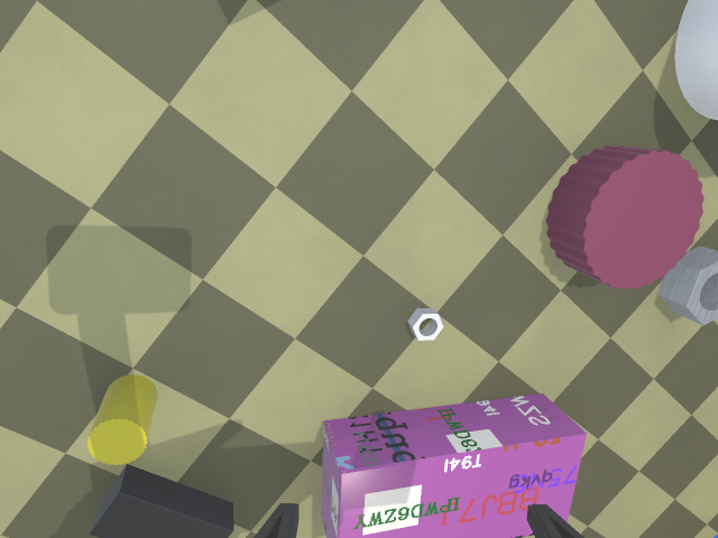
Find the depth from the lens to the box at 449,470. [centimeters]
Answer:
21 cm
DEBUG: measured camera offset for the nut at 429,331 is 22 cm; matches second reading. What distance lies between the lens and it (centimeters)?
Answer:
22 cm
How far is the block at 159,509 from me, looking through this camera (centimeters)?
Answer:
20 cm
